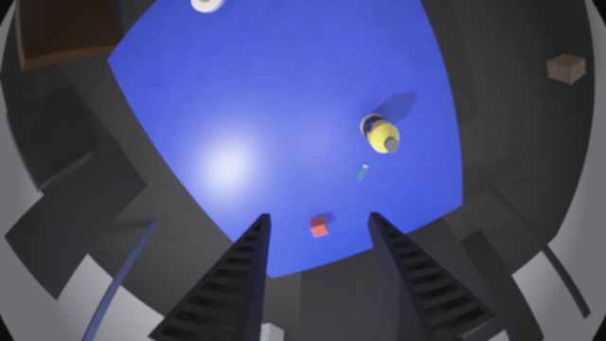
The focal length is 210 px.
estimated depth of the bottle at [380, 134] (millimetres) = 403
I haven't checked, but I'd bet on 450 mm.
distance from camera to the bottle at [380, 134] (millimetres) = 403
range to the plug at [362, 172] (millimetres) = 558
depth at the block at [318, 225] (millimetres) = 605
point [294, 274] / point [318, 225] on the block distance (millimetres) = 1440
